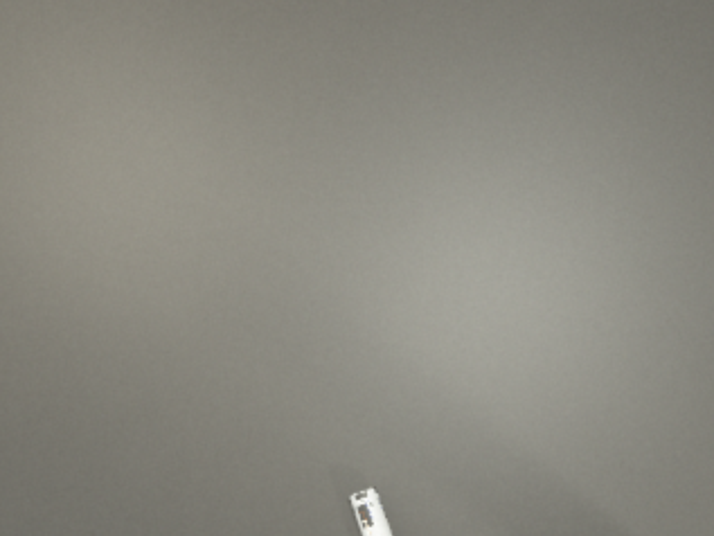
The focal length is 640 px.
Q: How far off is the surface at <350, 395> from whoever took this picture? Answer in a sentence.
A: The camera sees the surface at <350, 395> at a depth of 428 mm.
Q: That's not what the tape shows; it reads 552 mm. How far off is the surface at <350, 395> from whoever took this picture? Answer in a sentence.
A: The z-distance from the camera to the surface at <350, 395> is 552 mm.
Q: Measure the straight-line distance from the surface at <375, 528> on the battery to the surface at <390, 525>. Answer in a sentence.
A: The vector from the surface at <375, 528> on the battery to the surface at <390, 525> has a length of 26 mm.
